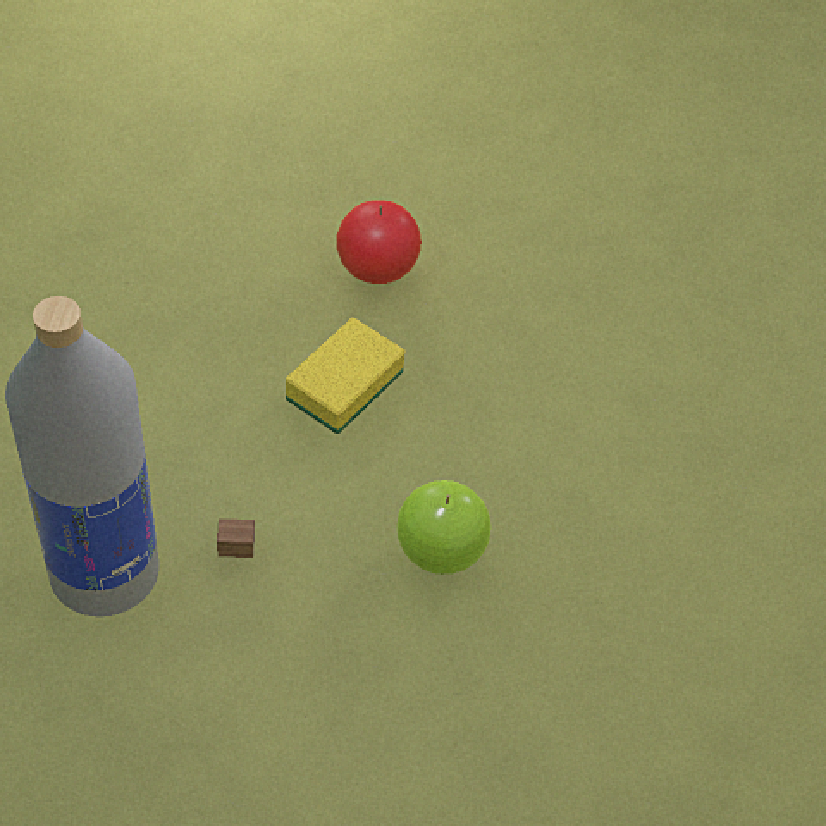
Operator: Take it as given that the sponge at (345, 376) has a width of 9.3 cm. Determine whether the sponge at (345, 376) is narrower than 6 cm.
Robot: Nope.
